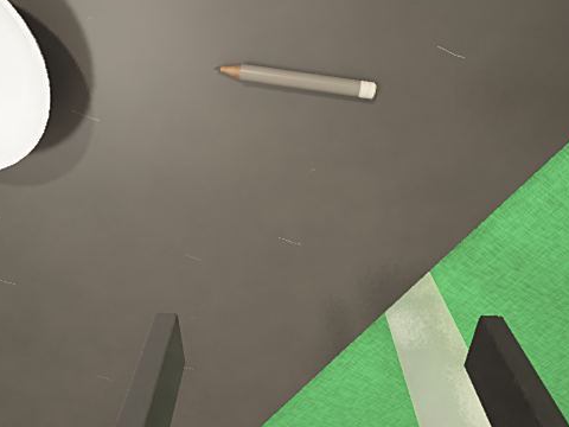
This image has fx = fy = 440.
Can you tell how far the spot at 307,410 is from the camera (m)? 1.458 metres
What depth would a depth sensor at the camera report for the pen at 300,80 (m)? 0.242 metres
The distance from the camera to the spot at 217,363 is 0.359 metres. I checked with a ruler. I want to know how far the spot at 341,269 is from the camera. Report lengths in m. 0.314 metres
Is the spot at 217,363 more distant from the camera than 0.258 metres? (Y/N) Y
